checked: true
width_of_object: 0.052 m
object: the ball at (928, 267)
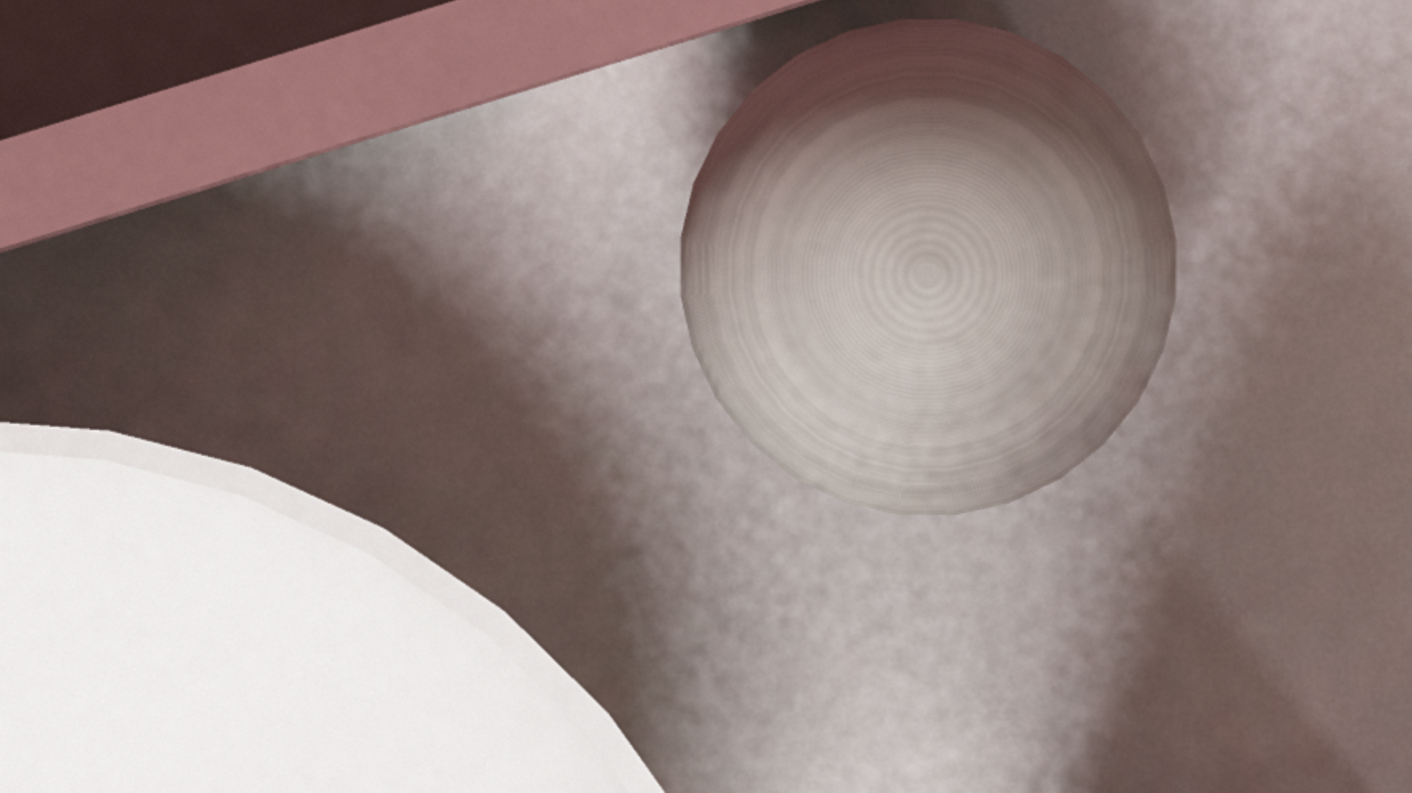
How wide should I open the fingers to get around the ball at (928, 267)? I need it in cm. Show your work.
Real size: about 5.2 cm, as given
Answer: 5.2 cm
